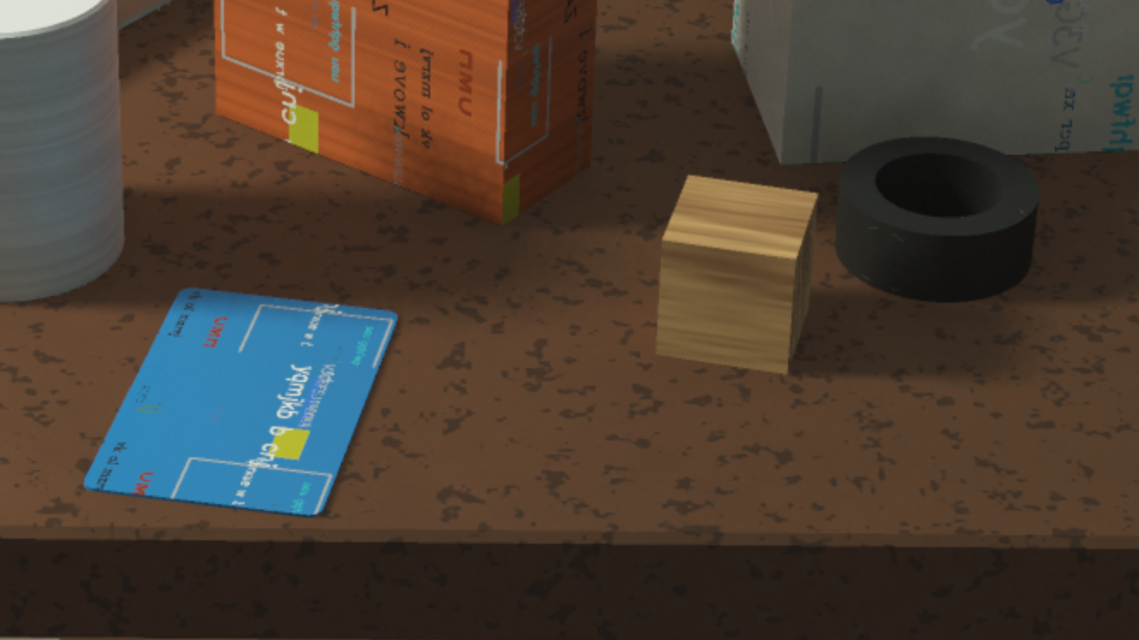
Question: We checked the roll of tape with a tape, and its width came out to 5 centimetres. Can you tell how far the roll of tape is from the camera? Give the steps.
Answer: Physical size = 5.0 cm (your figure)
Opposite edges: (838, 209), (1035, 229)
Size in the image = √((1035 - 838)² + (229 - 209)²) = 198 px
Focal length ≈ 3440 px
Depth = focal length × physical size / size in the image = 3440 × 5.0 / 198 = 86.9 cm
